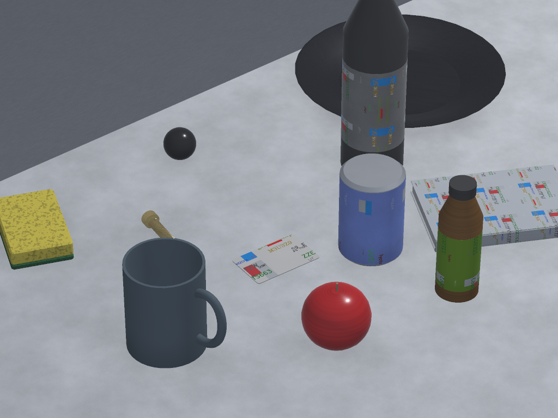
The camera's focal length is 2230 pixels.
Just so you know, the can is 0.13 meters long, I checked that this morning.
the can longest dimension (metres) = 0.13
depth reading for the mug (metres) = 2.39
